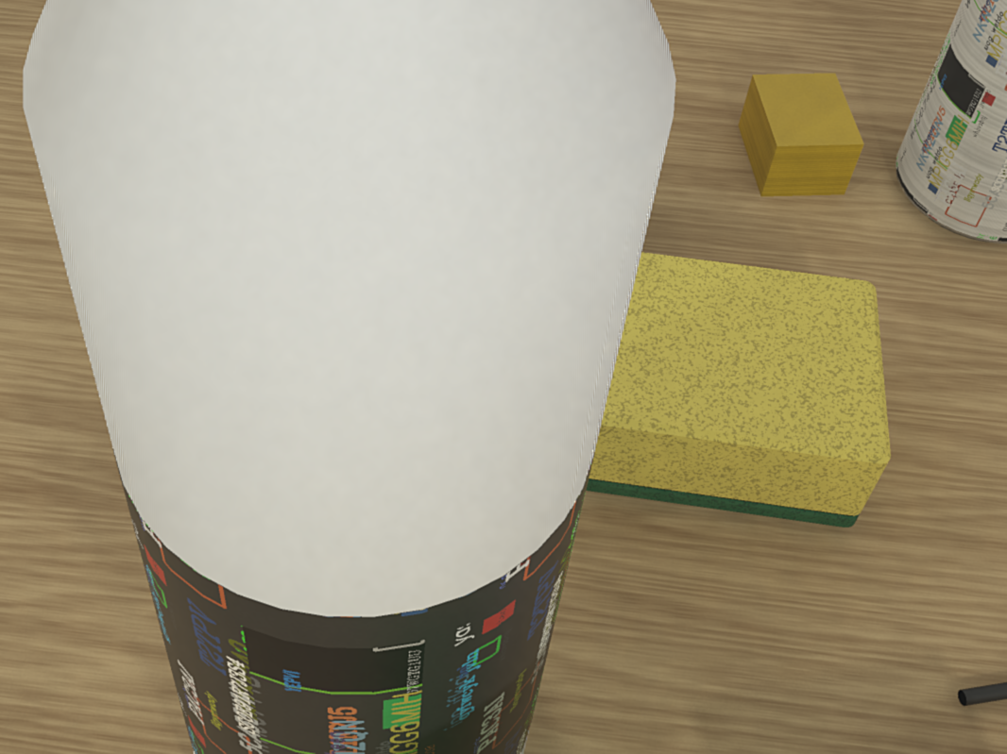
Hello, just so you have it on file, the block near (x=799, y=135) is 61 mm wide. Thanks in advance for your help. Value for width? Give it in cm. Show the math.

Physical size = 6.1 cm (given)
There's nothing to calculate: the width is 6.1 cm.
